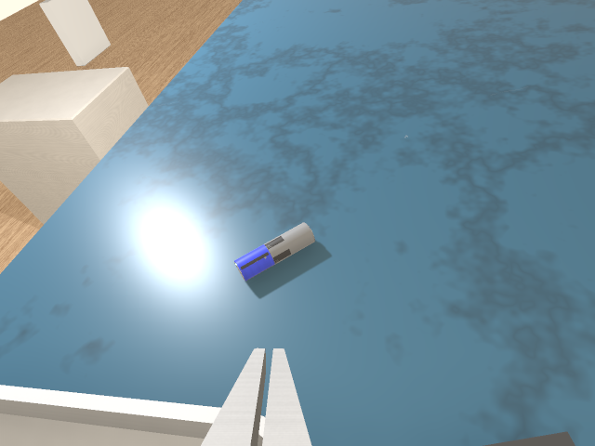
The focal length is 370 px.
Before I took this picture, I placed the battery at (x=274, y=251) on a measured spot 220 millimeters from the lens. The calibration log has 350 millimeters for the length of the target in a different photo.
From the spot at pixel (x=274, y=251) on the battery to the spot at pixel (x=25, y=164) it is 1301 millimeters.
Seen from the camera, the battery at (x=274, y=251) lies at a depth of 220 millimeters.
